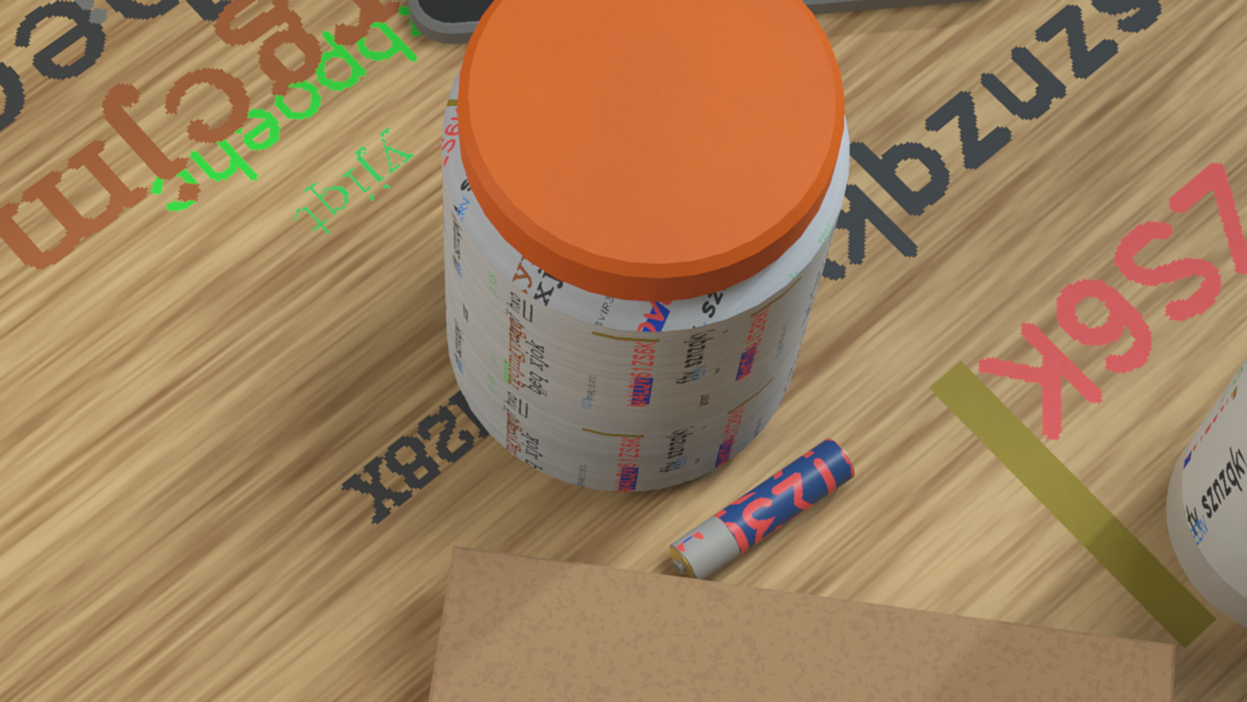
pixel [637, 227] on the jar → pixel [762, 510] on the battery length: 11 cm.
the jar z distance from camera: 50 cm.
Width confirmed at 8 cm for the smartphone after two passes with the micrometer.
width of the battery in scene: 1 cm.
